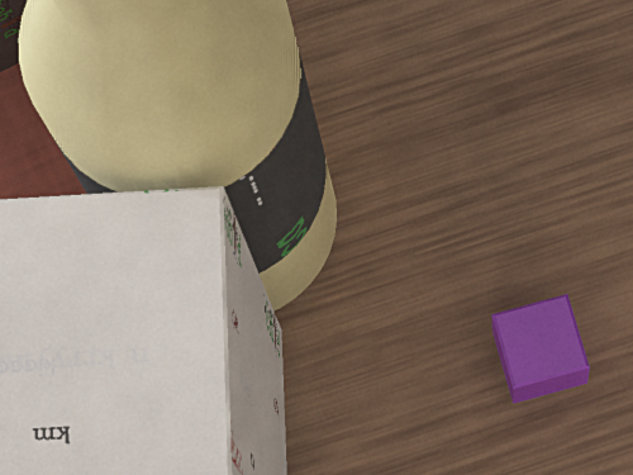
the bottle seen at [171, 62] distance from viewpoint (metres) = 0.471
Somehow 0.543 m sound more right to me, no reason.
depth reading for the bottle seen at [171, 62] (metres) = 0.471
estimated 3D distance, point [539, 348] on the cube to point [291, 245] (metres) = 0.071
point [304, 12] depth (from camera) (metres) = 0.654
